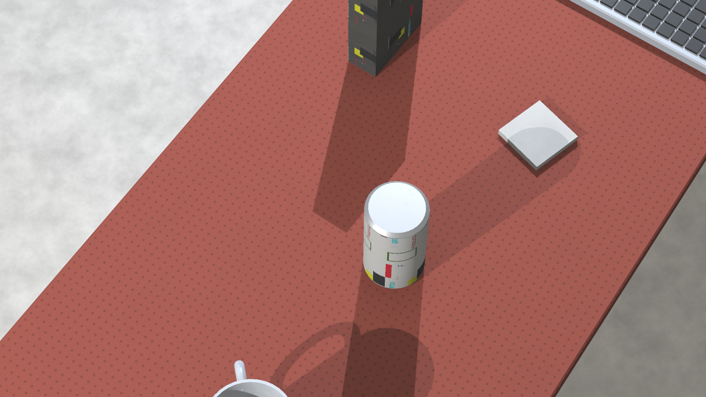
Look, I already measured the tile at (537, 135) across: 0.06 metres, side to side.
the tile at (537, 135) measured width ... 0.06 metres
